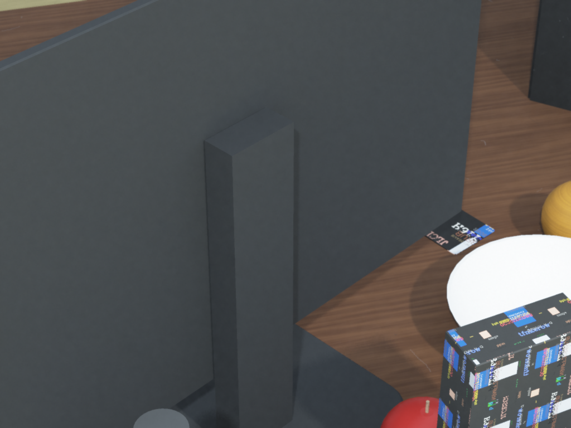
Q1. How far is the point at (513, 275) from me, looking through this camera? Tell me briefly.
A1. About 117.6 cm.

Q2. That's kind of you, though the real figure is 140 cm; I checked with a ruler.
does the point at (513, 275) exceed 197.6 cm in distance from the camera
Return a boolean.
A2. False

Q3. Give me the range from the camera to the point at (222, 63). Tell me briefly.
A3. 101.9 cm.

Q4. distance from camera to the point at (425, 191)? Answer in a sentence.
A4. The depth is 131.4 cm.

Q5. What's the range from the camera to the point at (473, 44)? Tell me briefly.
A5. Depth: 126.3 cm.

